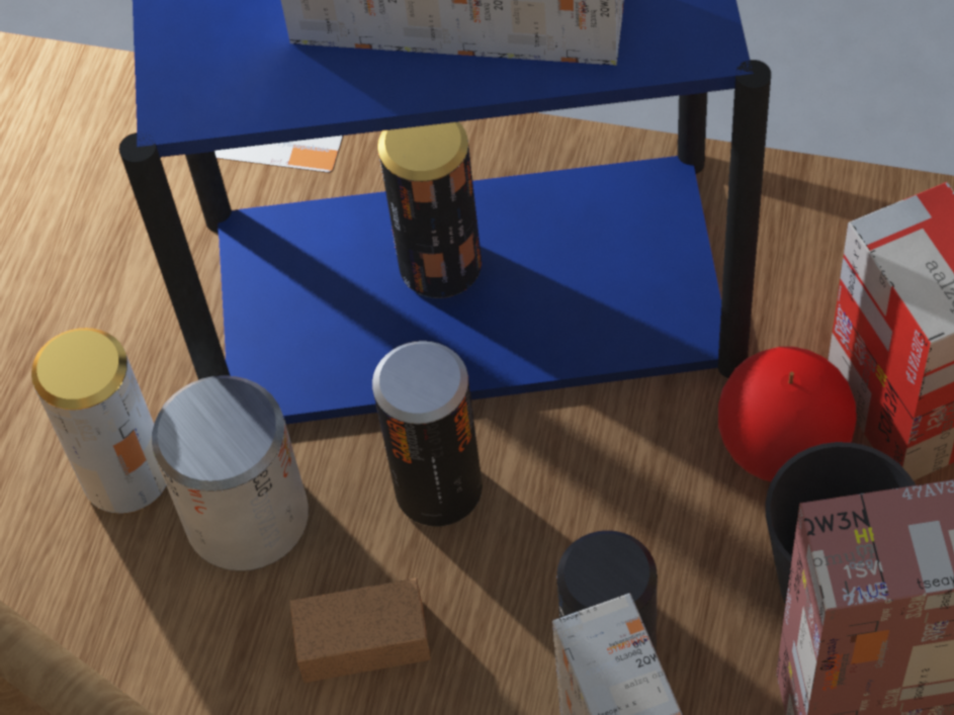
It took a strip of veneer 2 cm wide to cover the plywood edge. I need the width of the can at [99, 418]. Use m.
about 0.052 m

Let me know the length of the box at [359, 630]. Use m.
about 0.074 m

